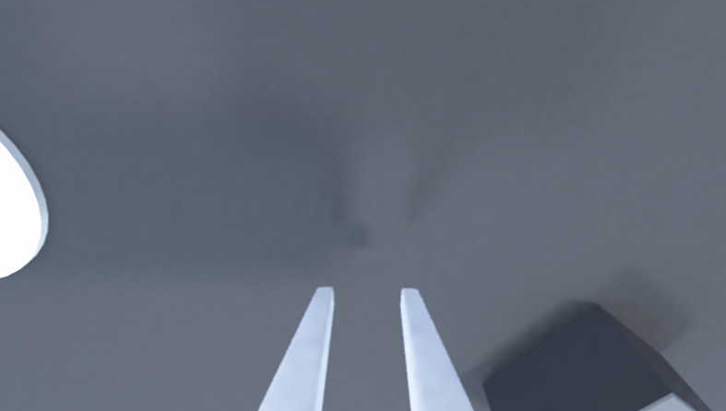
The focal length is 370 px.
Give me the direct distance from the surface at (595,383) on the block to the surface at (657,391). 21 mm or so.
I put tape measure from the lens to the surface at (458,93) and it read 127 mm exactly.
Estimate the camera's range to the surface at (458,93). The depth is 127 mm.
